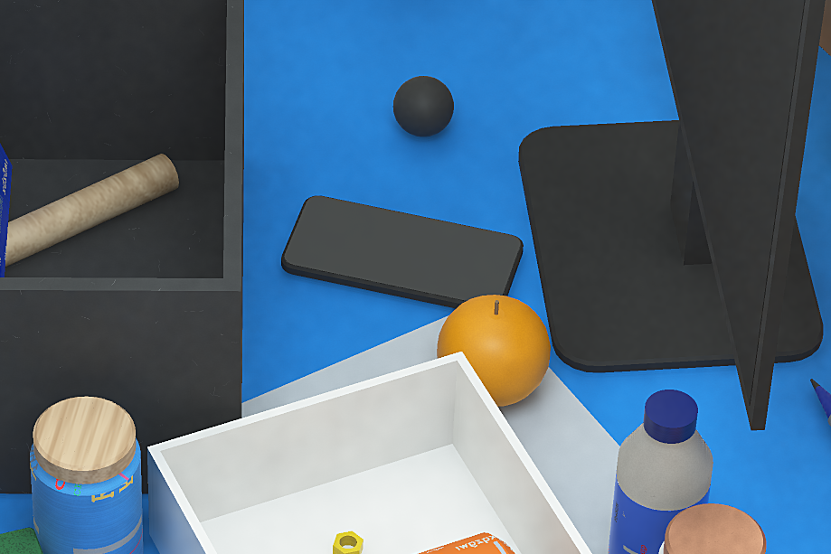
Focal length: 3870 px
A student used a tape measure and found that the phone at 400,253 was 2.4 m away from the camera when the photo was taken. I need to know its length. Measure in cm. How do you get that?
Depth = 240.0 cm (from the question)
Opposite edges: (292, 232), (514, 277)
Size in pixels = sqrt((514 - 292)^2 + (277 - 232)^2) = 227 px
Physical size = depth * size in pixels / focal length = 240.0 * 227 / 3870 = 14.1 cm
